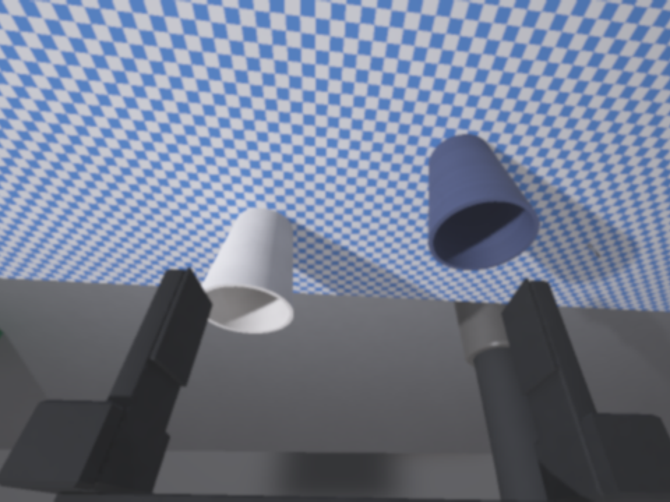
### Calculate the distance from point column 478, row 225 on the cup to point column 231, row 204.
Point column 478, row 225 on the cup and point column 231, row 204 are 20 centimetres apart.

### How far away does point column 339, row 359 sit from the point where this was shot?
The distance between the lens and point column 339, row 359 is 212.5 centimetres.

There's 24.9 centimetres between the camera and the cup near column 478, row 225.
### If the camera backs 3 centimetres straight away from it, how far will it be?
That comes to 27.9 centimetres.

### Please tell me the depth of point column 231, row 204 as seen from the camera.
Measured from the camera, point column 231, row 204 is 30.8 centimetres away.

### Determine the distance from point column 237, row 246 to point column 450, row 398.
A string stretched from point column 237, row 246 to point column 450, row 398 would measure 276.6 centimetres.

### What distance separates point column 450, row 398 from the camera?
In camera coordinates, point column 450, row 398 has a depth of 261.8 centimetres.

